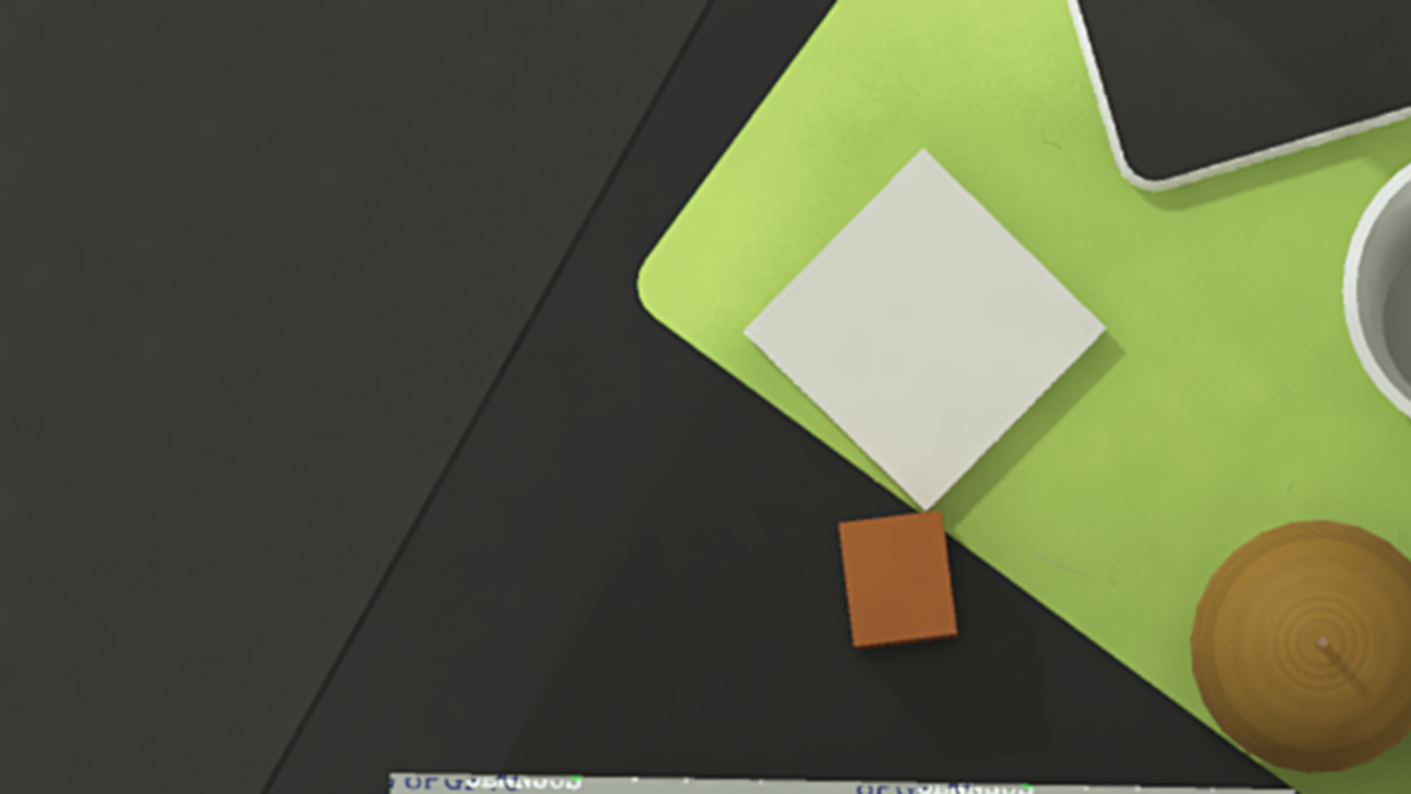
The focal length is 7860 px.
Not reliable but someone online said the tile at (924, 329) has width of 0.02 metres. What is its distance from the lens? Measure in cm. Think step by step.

Real span ≈ 6.6 cm
Opposite edges: (832, 240), (1016, 420)
Span in the image = √((1016 − 832)² + (420 − 240)²) = 257 px
Depth = focal length × real span / span in the image = 7860 × 6.6 / 257 = 201.9 cm
